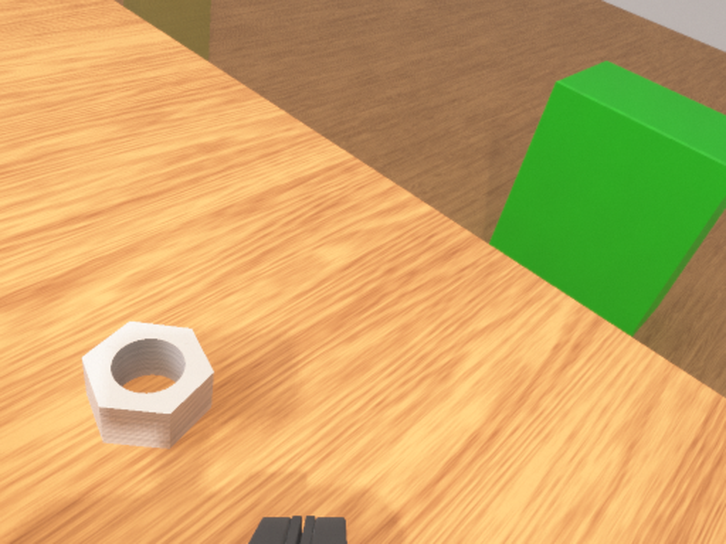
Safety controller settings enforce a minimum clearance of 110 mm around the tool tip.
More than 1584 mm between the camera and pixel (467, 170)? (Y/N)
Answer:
Y.
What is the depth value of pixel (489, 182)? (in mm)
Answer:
2135 mm.
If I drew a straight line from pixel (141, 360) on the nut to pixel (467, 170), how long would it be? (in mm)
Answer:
2011 mm.
